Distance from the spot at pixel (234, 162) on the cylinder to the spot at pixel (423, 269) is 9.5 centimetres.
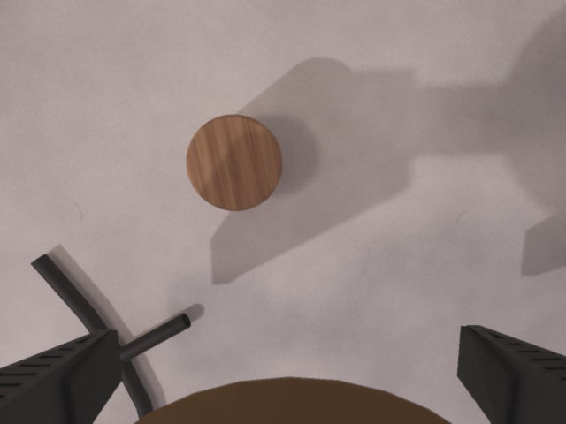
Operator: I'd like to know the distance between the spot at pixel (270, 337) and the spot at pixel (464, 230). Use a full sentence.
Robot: Taking depth into account, the spot at pixel (270, 337) and the spot at pixel (464, 230) are 9.6 centimetres apart.
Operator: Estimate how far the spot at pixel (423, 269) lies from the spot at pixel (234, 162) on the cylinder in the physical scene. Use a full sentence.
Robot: From the spot at pixel (234, 162) on the cylinder to the spot at pixel (423, 269) it is 9.5 centimetres.
